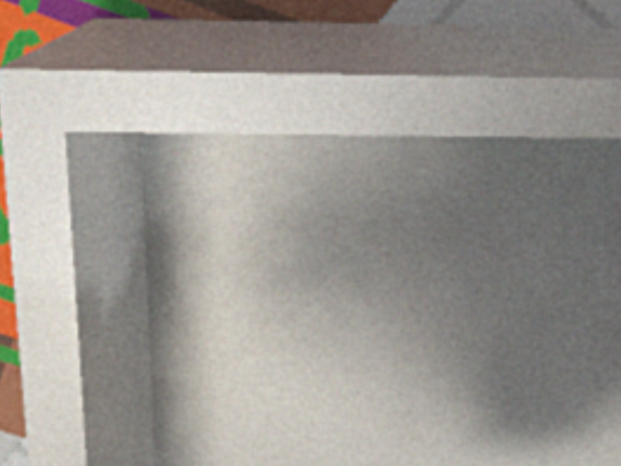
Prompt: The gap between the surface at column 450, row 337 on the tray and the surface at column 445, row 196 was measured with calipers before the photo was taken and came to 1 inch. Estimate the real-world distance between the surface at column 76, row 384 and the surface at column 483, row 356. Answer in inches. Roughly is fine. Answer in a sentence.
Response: I get 3 inches.

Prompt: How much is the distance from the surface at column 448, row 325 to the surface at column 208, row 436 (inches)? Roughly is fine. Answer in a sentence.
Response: I get 2 inches.

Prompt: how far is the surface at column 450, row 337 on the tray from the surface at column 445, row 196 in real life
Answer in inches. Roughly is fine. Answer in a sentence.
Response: No need to estimate: it's 1 inch.

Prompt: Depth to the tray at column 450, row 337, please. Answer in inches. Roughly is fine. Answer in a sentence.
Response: The camera is 6 inches from the tray at column 450, row 337.

